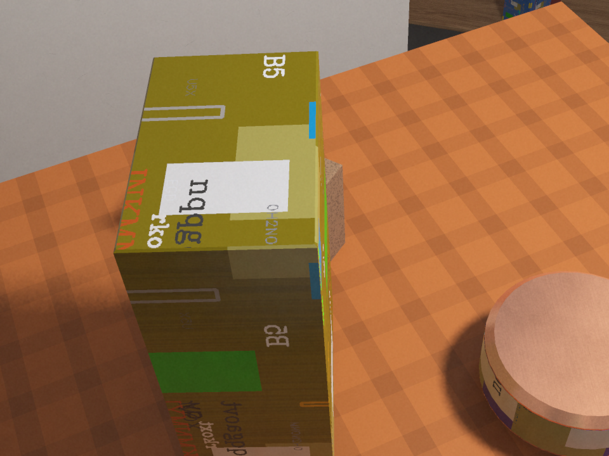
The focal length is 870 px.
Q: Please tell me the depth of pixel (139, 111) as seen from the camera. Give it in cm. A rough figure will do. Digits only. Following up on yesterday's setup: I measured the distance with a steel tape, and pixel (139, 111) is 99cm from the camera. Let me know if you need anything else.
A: 99
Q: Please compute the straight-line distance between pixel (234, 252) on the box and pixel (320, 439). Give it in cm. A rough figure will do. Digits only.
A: 15
